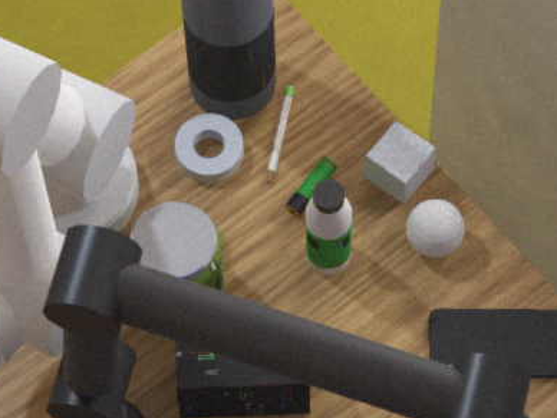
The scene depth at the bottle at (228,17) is 2.5 m.
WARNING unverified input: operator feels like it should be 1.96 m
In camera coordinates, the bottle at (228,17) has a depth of 2.5 m.
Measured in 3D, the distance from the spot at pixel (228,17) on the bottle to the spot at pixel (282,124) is 0.21 m.
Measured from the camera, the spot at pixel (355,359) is 2.14 m away.
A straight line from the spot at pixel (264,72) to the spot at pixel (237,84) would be 0.03 m long.
